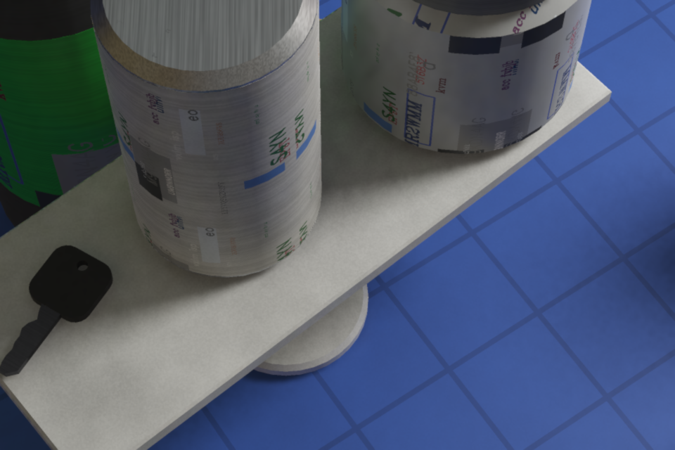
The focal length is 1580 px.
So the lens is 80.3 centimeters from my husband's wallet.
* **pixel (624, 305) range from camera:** 64.8 centimeters
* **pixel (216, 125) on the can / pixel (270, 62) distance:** 2.7 centimeters
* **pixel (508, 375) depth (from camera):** 63.3 centimeters
